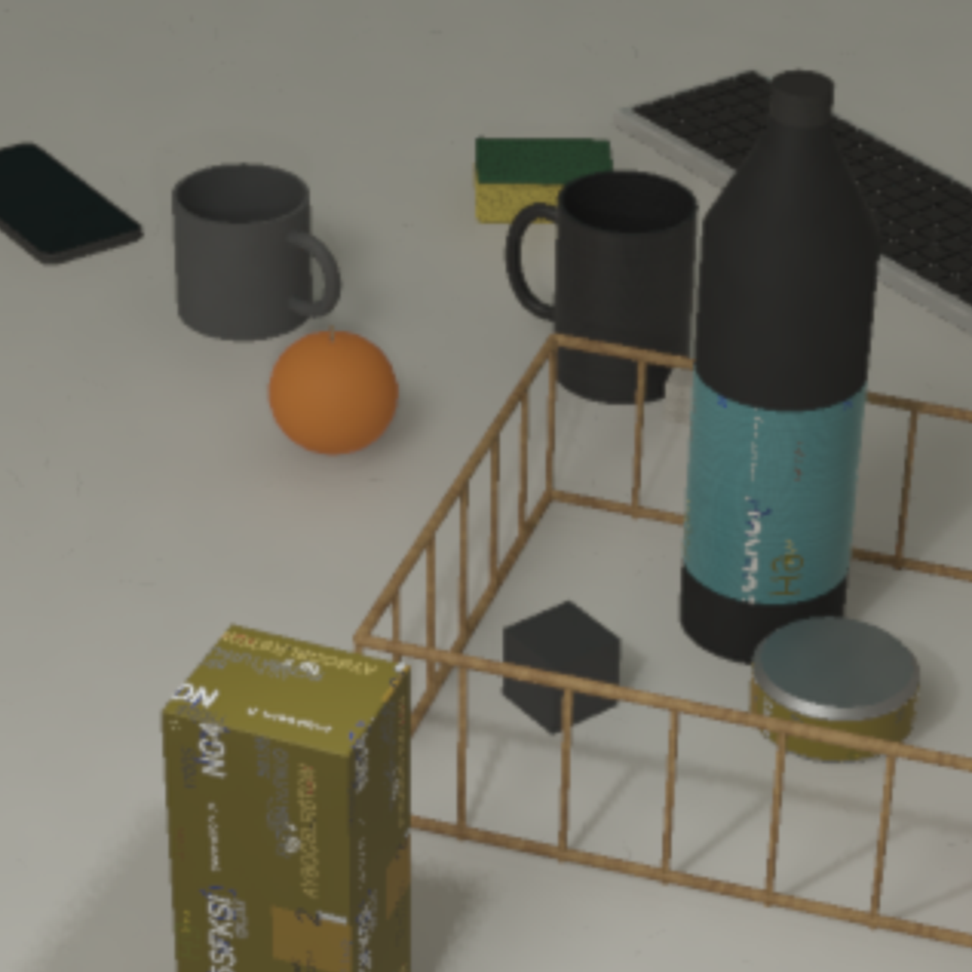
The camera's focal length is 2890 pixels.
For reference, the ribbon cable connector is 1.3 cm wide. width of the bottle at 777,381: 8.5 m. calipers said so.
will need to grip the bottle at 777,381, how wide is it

About 8.5 cm, going by the photo. Is 8.5 m a typo?

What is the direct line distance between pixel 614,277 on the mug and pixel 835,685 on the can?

approximately 34.1 cm

